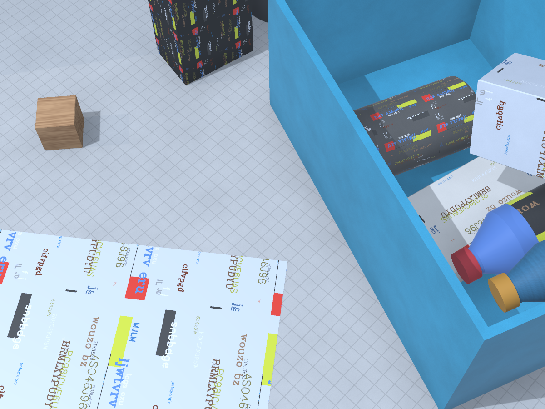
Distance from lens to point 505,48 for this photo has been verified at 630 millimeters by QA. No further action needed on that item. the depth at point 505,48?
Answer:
630 millimeters
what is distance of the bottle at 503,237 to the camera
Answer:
494 millimeters
